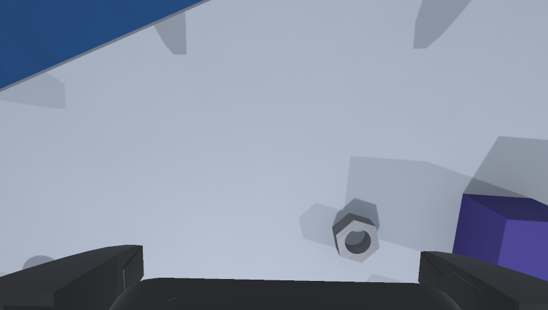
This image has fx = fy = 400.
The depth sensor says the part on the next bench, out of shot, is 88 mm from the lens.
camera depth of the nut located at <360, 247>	259 mm.
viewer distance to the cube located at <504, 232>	217 mm.
